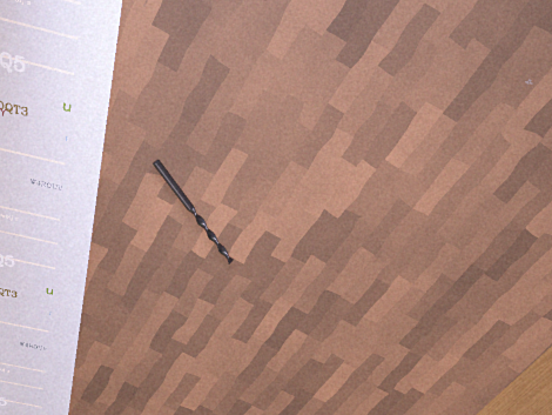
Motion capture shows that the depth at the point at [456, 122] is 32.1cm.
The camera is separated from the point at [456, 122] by 32.1cm.
